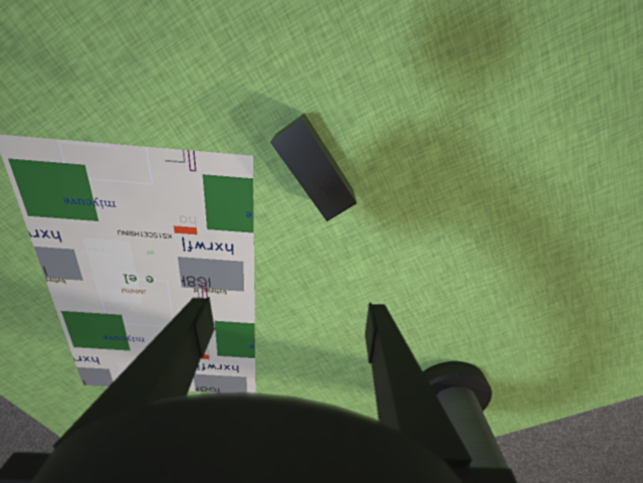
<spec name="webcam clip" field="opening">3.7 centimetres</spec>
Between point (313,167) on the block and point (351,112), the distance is 5.8 centimetres.
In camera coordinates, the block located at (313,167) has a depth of 24.7 centimetres.
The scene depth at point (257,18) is 23.5 centimetres.
